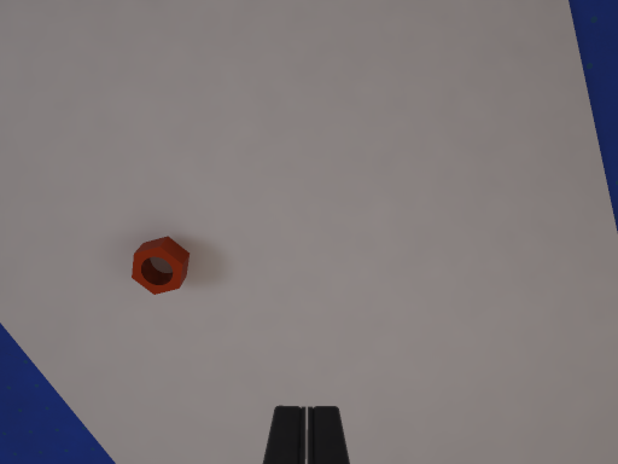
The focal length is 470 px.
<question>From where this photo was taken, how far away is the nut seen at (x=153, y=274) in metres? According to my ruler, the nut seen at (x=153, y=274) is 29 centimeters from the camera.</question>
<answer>0.29 metres</answer>
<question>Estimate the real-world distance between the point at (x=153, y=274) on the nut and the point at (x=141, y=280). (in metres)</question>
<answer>about 0.01 metres</answer>
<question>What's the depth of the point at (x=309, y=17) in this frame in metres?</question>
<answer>about 0.234 metres</answer>
